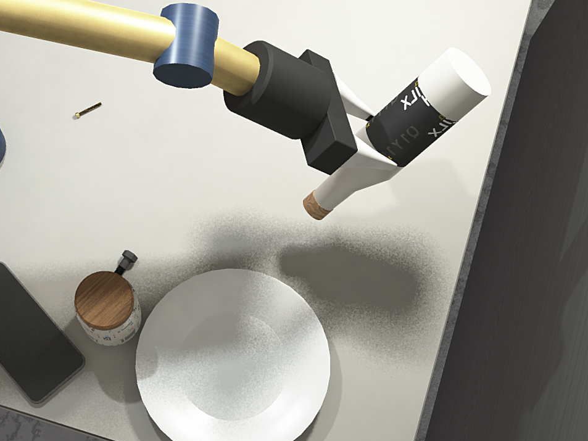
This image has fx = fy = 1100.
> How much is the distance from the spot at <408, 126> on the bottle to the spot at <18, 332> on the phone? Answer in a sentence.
The distance is about 48.3 cm.
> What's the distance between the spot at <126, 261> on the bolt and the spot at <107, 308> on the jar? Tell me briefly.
Somewhere around 11 cm.
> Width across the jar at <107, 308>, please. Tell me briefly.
Approximately 6.5 cm.
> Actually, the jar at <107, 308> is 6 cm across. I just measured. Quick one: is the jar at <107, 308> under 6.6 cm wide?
Yes
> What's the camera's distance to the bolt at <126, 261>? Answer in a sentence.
The depth is 115.7 cm.
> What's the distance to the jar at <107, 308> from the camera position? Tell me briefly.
Depth: 106.6 cm.
